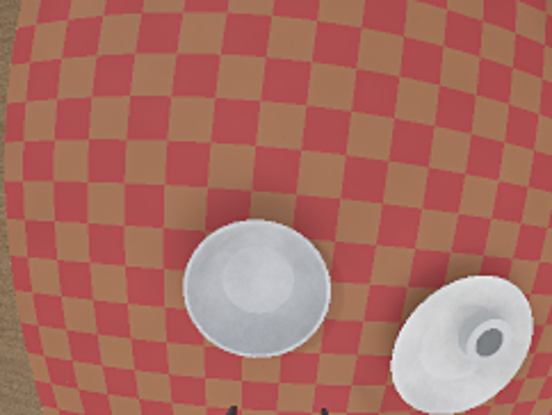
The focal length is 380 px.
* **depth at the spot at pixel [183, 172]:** 0.3 m
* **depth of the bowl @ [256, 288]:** 0.32 m
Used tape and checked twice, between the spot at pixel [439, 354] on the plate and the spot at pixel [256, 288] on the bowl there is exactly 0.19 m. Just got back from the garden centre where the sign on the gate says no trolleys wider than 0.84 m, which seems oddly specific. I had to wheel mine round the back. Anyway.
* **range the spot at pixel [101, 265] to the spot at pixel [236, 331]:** 0.13 m
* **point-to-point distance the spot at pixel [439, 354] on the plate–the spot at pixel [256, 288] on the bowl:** 0.19 m
